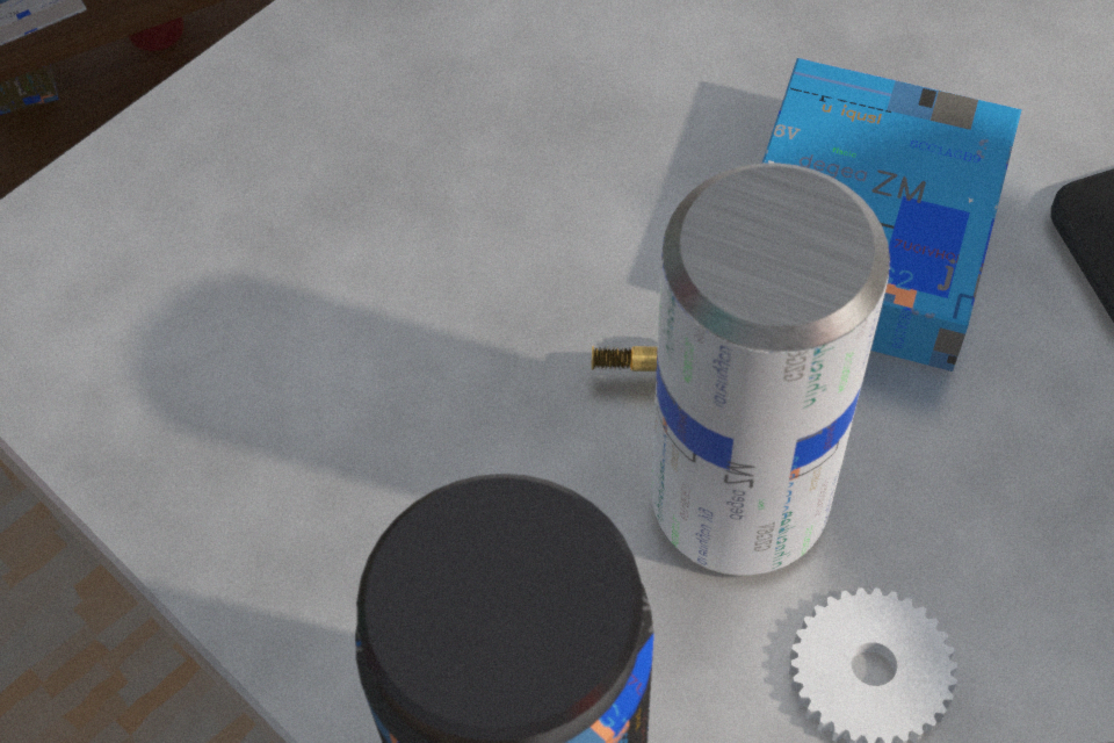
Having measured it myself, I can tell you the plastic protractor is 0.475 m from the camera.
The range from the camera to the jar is 0.352 m.
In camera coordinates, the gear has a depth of 0.484 m.
